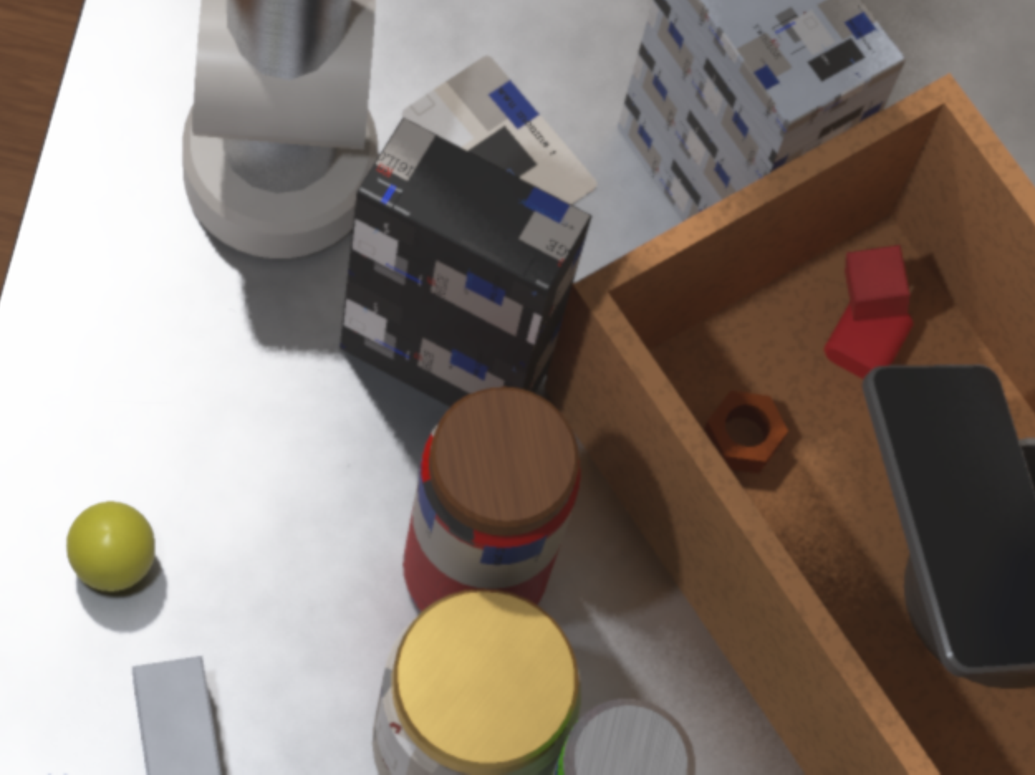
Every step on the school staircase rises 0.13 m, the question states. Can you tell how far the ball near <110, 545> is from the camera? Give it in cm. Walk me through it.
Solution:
Real size ≈ 3.9 cm
Edge pixels: (65, 545), (154, 545)
Apparent size = 154 − 65 = 89 px
Focal length ≈ 3080 px
Distance from the camera = focal length × real size / apparent size = 3080 × 3.9 / 89 = 135.0 cm
